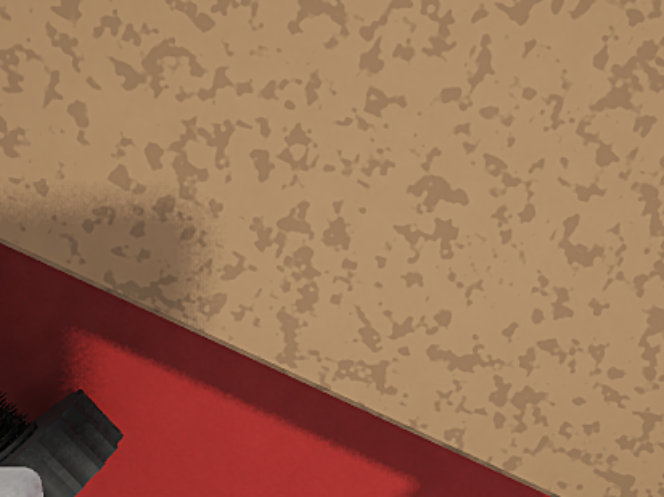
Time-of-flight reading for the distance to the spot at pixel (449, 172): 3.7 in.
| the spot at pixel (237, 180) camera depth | 3.8 in |
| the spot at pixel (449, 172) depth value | 3.7 in |
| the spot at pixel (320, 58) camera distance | 3.6 in |
